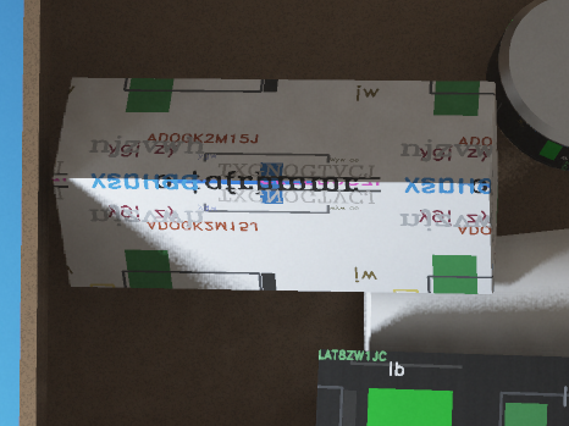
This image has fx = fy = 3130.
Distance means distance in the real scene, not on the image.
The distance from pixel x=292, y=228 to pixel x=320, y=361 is 0.2 feet.
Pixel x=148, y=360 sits 5.1 feet from the camera.
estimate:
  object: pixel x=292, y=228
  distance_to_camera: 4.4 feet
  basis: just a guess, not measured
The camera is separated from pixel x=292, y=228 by 4.8 feet.
